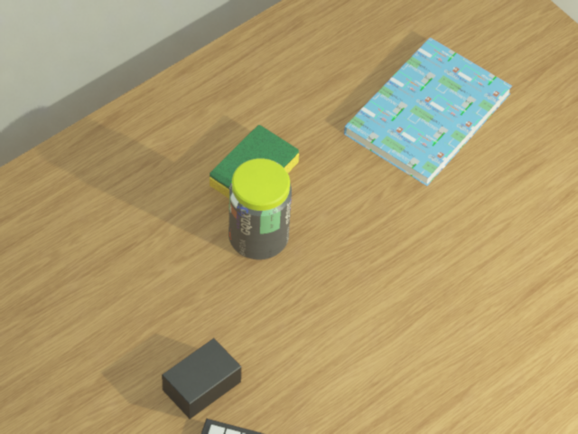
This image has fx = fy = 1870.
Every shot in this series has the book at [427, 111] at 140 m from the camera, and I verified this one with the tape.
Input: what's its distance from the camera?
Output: About 2.47 m, going by the photo. Is 140 m a typo?
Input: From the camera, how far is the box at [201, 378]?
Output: About 2.2 m
